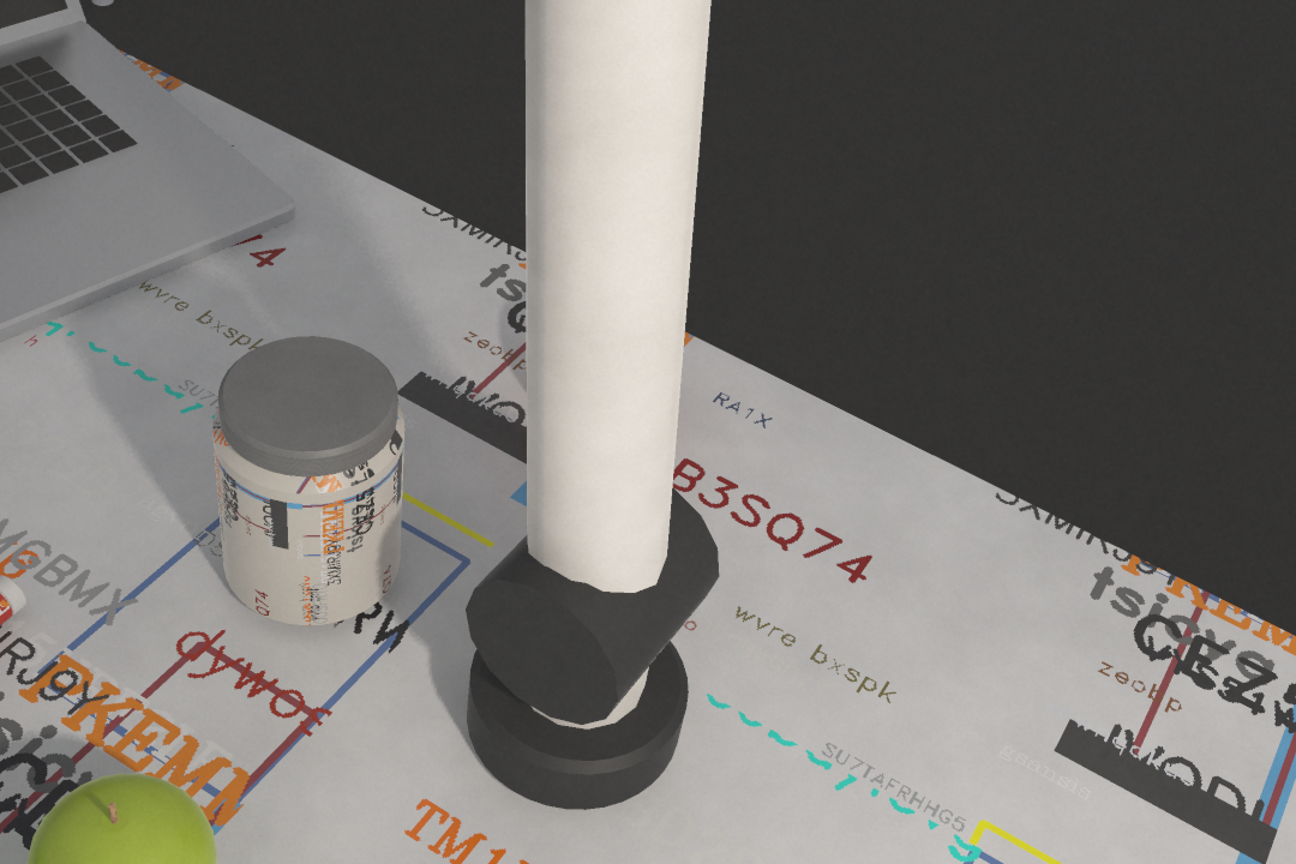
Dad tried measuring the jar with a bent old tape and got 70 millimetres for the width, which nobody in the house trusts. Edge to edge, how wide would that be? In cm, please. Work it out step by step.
Depth ~ 68.8 cm
Edges: (216, 480), (402, 480)
Size in pixels = 402 - 216 = 186 px
Focal length ~ 1600 px
Real size = depth * size in pixels / focal length = 68.8 * 186 / 1600 = 8.0 cm
